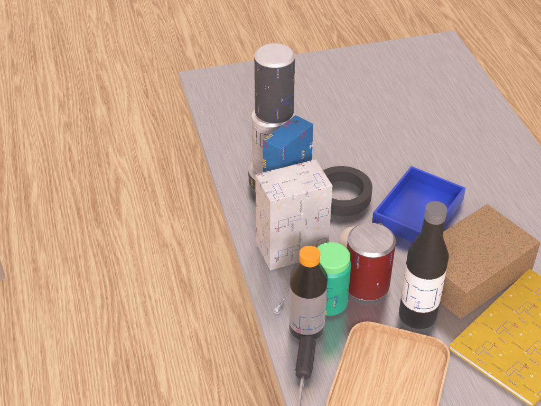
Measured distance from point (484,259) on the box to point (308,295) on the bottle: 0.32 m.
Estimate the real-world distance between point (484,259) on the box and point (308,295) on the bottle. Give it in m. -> 0.32 m
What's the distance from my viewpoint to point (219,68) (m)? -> Approx. 2.01 m
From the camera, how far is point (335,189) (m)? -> Approx. 1.72 m
